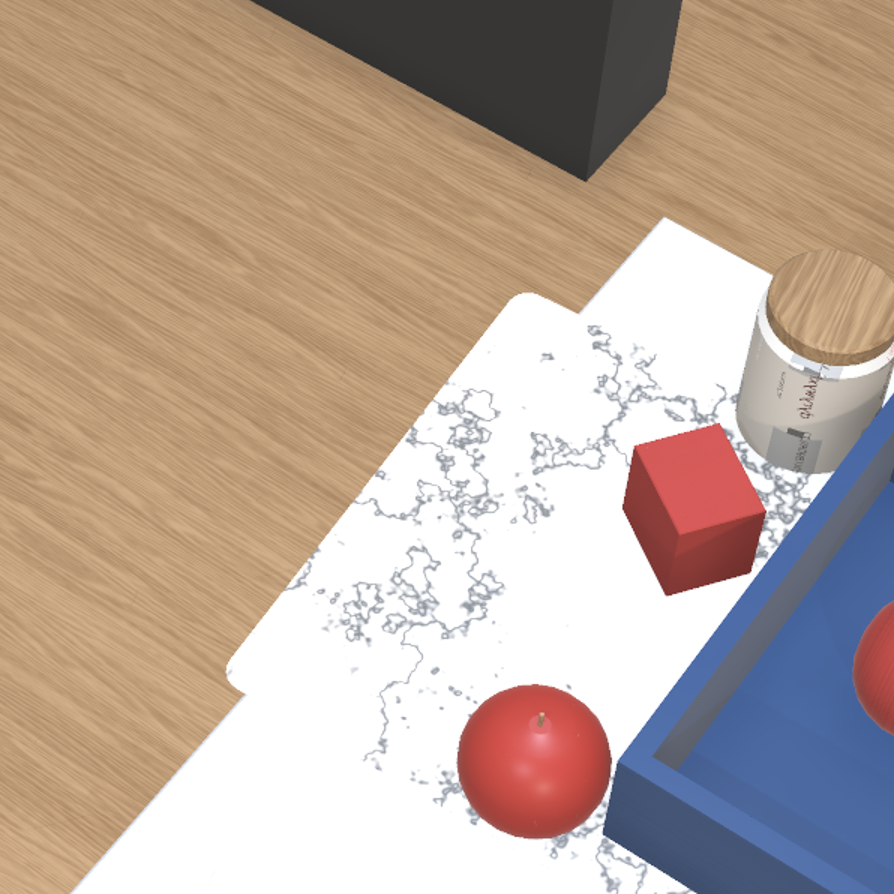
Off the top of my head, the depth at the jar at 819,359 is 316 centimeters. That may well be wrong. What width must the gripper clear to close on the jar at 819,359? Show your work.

Distance from the camera ≈ 162.3 cm
Edge pixels: (750, 344), (890, 379)
Apparent size = √((890 - 750)² + (379 - 344)²) = 144 px
Focal length ≈ 2950 px
Real size = distance from the camera × apparent size / focal length = 162.3 × 144 / 2950 = 7.9 cm
